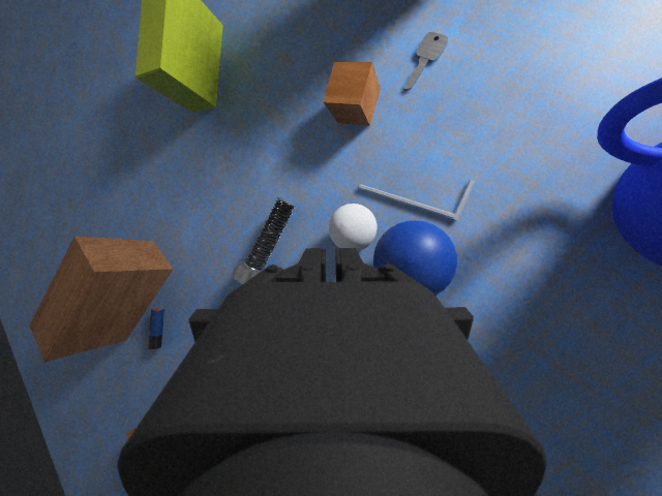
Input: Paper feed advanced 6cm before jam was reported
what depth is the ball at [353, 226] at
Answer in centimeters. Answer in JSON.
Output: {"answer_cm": 18.5}
